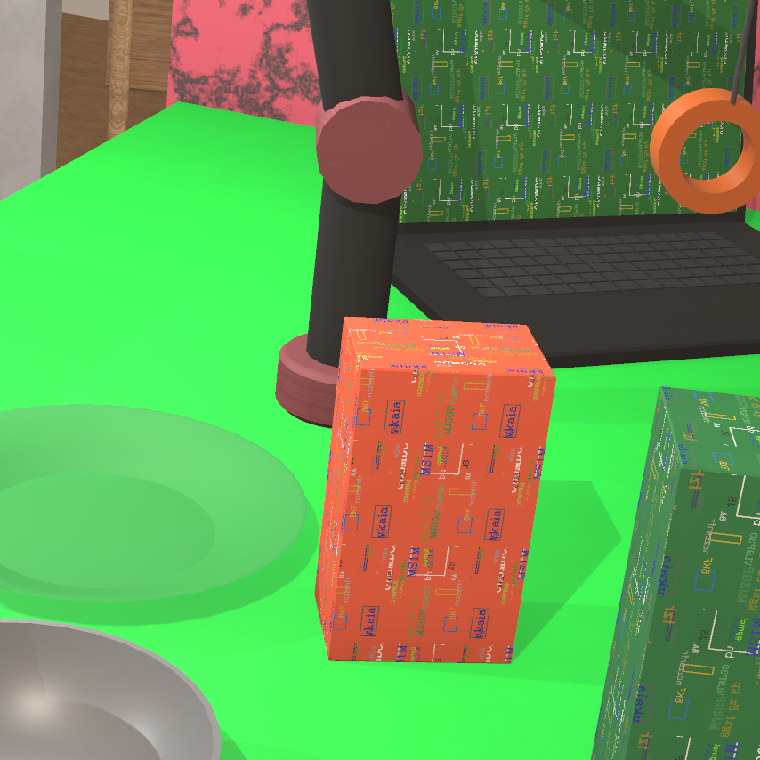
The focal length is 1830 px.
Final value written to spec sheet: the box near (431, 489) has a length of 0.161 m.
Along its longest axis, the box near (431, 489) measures 0.161 m.
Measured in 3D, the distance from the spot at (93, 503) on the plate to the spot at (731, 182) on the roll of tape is 0.384 m.
